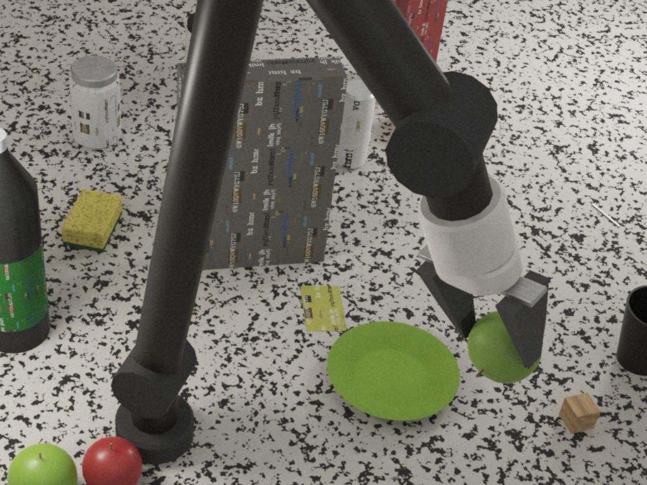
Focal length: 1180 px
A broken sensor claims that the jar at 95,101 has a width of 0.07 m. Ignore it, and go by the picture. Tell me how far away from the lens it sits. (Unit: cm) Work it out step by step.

Physical span ≈ 7.3 cm
Edge pixels: (70, 103), (120, 101)
Span in the image = sqrt((120 - 70)^2 + (103 - 101)^2) = 50 px
Distance from the camera = focal length * physical span / span in the image = 1180 * 7.3 / 50 = 172.3 cm
